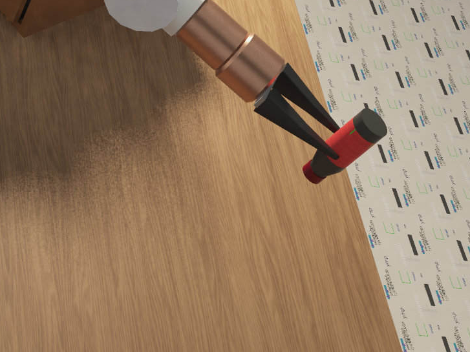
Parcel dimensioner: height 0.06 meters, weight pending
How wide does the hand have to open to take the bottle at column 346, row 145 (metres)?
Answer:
Maybe 0.04 meters.
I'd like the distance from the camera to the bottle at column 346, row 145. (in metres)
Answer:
About 1.51 meters.
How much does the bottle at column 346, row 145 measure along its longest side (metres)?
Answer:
It measures roughly 0.12 meters.
